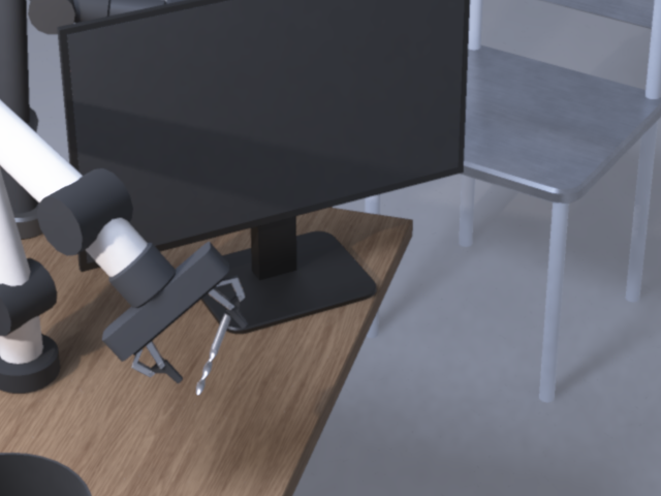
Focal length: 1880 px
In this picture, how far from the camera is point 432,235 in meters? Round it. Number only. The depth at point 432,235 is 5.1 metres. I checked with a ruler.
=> 5.1
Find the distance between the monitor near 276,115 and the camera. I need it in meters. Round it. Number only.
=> 3
